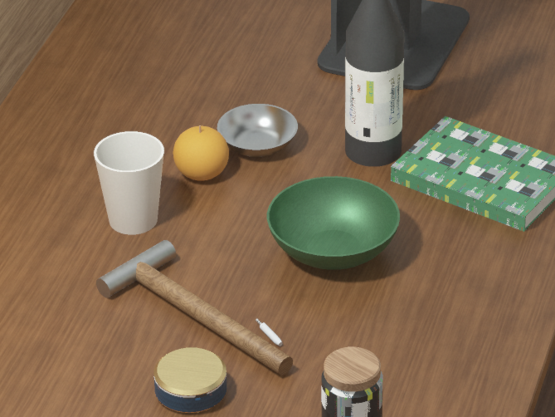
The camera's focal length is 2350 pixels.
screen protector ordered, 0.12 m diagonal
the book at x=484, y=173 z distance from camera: 3.07 m
